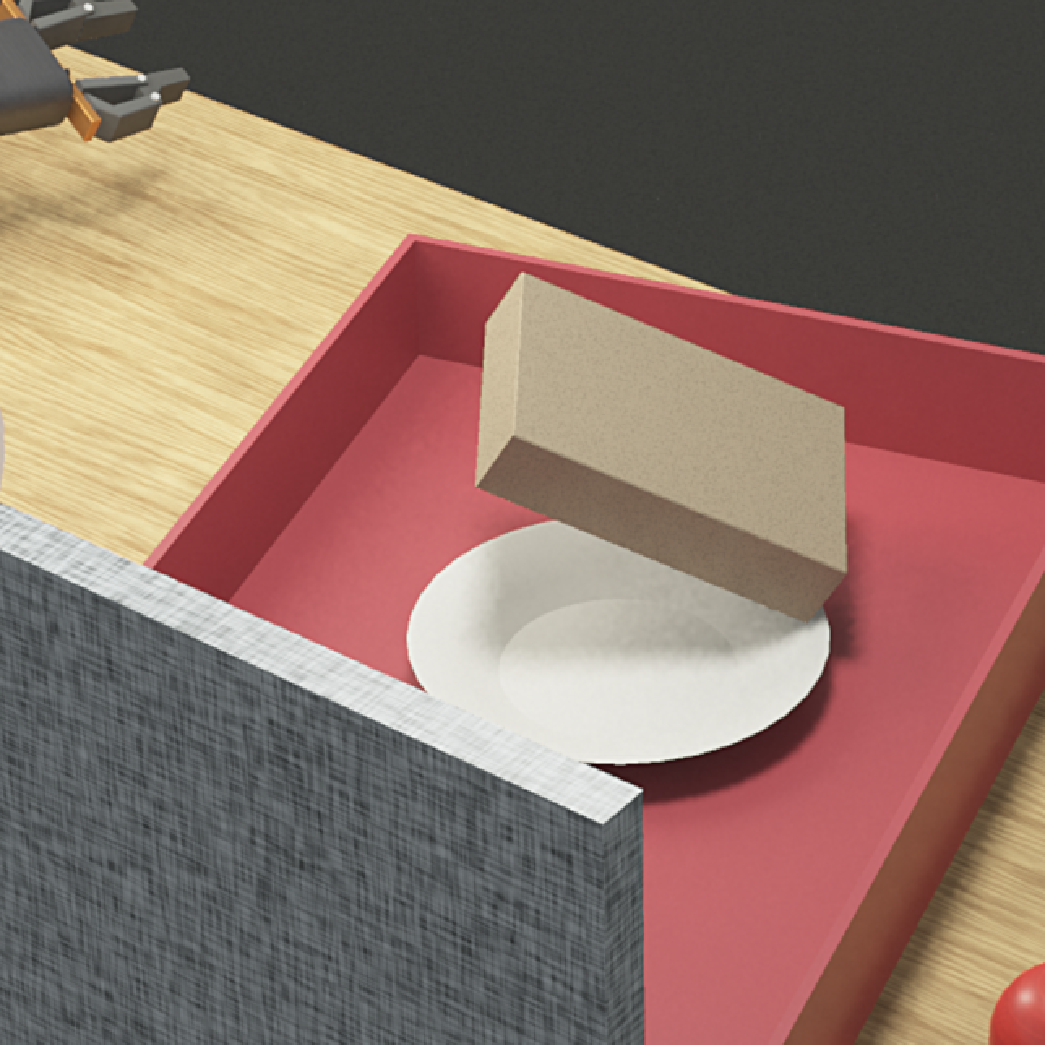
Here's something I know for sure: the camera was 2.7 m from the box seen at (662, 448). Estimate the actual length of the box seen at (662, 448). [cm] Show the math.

Distance from the camera = 270.0 cm (your figure)
Edges: (483, 373), (844, 525)
Span in the image = √((844 − 483)² + (525 − 373)²) = 392 px
Focal length ≈ 4930 px
True span = distance from the camera × span in the image / focal length = 270.0 × 392 / 4930 = 21.5 cm
